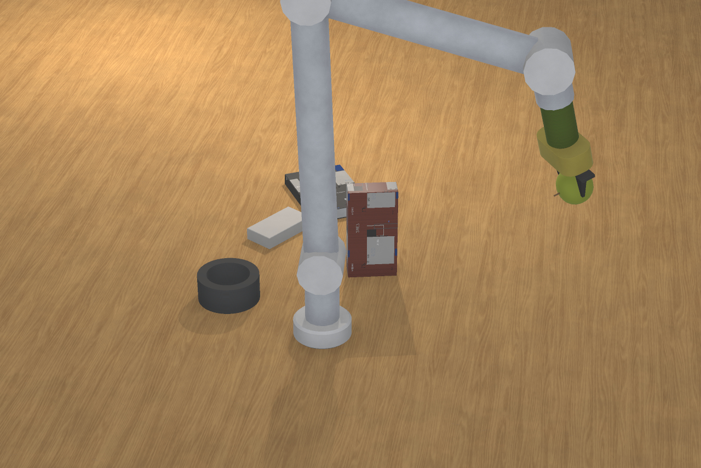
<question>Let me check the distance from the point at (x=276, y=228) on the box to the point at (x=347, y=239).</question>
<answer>0.19 m.</answer>
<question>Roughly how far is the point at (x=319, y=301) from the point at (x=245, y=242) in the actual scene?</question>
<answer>0.37 m.</answer>
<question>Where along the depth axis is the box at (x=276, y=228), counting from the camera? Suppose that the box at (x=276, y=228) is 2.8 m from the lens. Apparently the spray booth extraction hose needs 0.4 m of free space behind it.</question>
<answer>2.8 m.</answer>
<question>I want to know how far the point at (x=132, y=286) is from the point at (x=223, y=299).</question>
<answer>0.19 m.</answer>
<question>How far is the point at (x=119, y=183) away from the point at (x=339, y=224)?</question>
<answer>0.47 m.</answer>
